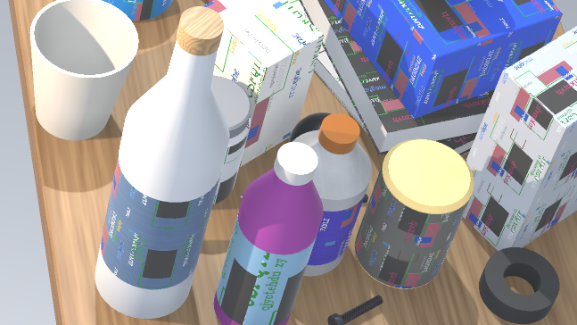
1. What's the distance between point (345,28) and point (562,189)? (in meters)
0.24
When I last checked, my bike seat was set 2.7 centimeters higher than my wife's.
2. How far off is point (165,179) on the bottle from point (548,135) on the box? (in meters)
0.32
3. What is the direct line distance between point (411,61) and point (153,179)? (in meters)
0.31
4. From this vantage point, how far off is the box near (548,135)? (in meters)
1.56
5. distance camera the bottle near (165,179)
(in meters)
1.43
